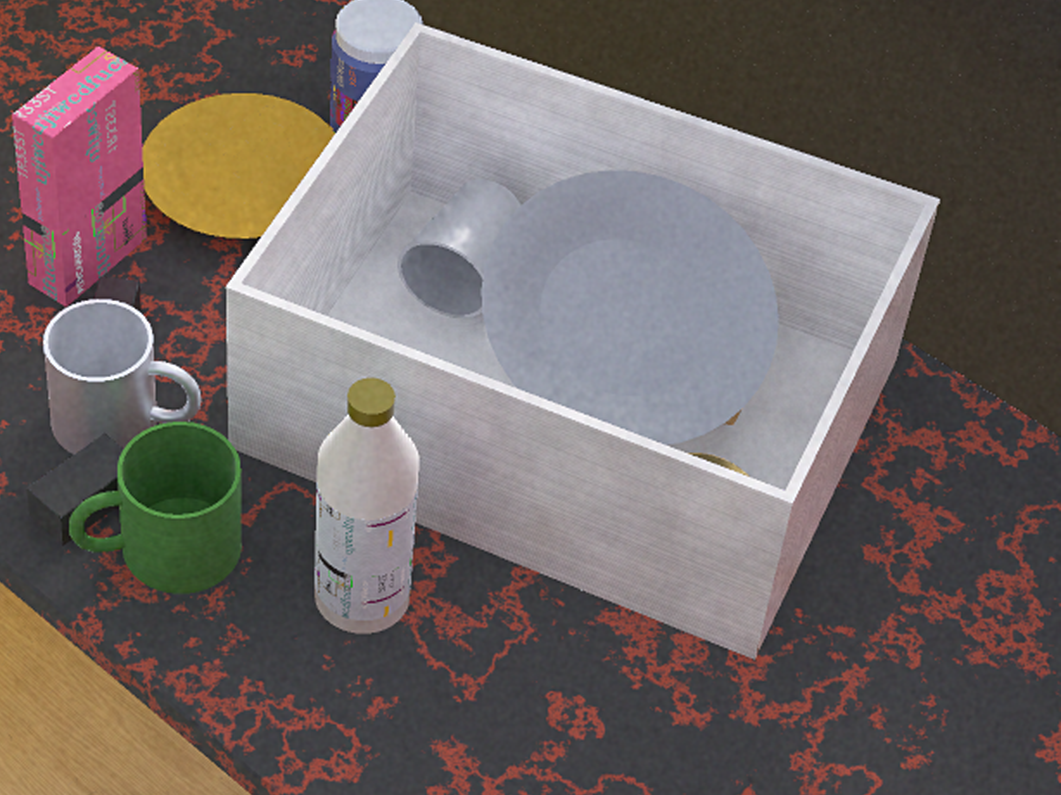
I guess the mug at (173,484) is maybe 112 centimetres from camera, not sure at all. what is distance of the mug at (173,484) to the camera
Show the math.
Physical span ≈ 9.7 cm
Endpoints: (118, 471), (241, 541)
Apparent span = √((241 - 118)² + (541 - 471)²) = 142 px
Focal length ≈ 2610 px
Depth = focal length · physical span / apparent span = 2610 · 9.7 / 142 = 178.3 cm
